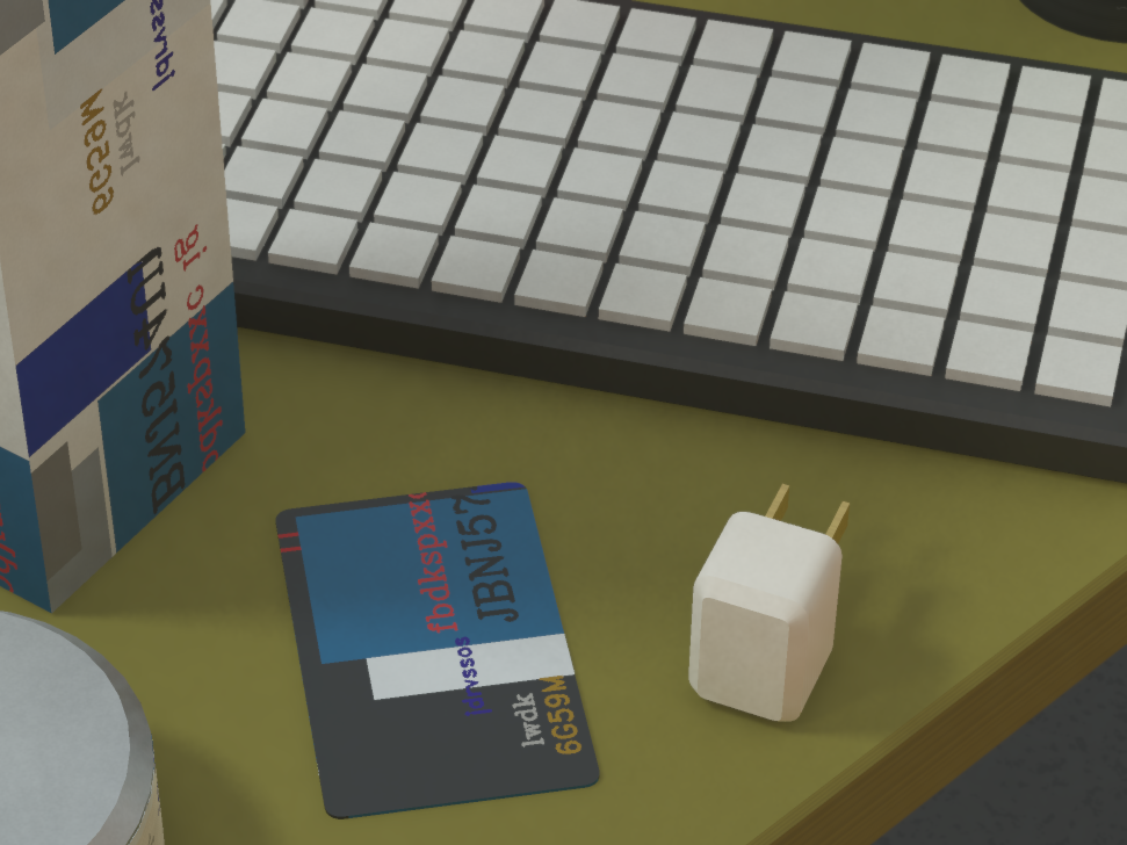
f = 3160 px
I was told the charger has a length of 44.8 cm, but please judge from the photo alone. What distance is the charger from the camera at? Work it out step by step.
True span ≈ 4.5 cm
Opposite edges: (751, 713), (778, 492)
Apparent span = √((778 - 751)² + (713 - 492)²) = 223 px
Distance from the camera = focal length × true span / apparent span = 3160 × 4.5 / 223 = 63.8 cm
